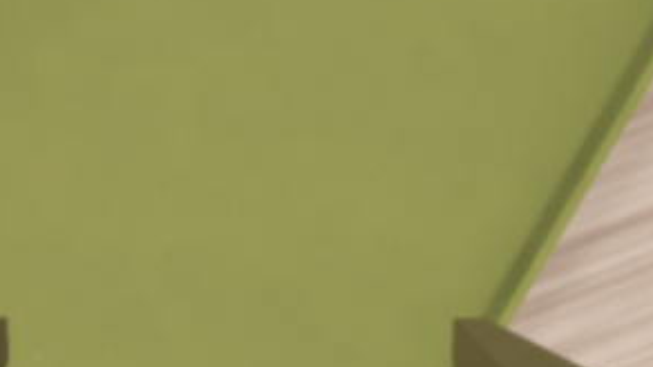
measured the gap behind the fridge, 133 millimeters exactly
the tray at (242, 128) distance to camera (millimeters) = 230
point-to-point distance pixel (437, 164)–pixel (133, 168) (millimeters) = 79
